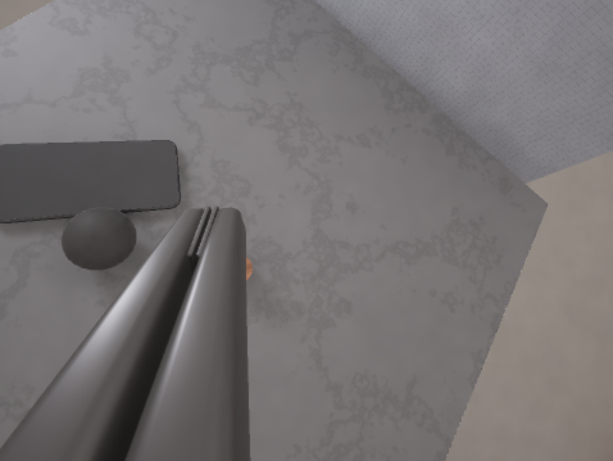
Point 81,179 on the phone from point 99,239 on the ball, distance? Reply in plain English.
It comes to 89 mm.
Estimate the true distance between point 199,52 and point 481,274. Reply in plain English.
About 464 mm, straight-line.
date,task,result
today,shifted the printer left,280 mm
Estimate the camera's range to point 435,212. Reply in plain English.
About 471 mm.
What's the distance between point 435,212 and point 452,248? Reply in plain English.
It comes to 52 mm.
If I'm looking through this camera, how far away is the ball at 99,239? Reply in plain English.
Around 321 mm.
